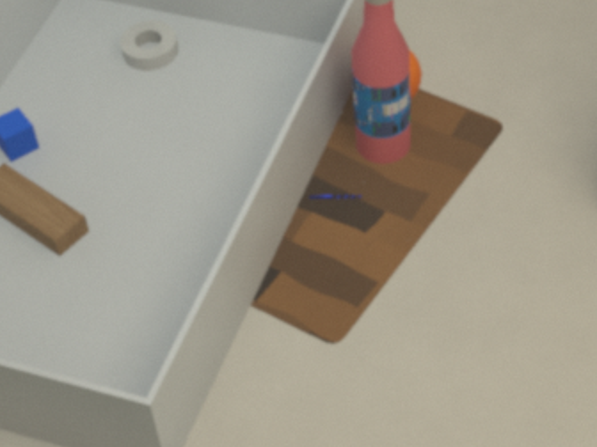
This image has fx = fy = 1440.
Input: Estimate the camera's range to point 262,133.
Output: 1.61 m
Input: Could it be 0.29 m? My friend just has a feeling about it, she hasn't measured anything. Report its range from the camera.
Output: 1.61 m
